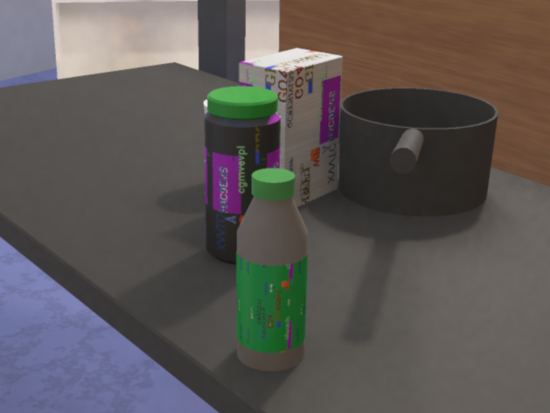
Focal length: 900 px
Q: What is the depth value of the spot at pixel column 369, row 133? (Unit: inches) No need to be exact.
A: Approximately 36 inches
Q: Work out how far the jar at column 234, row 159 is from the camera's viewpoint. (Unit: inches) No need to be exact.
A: Approximately 31 inches
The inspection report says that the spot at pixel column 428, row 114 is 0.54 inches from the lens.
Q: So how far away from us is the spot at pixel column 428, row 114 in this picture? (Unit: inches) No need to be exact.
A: It looks closer to 42 inches, so I'd double-check that 0.54 inches.
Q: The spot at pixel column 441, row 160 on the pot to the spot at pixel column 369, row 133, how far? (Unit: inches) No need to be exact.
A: Approximately 3 inches
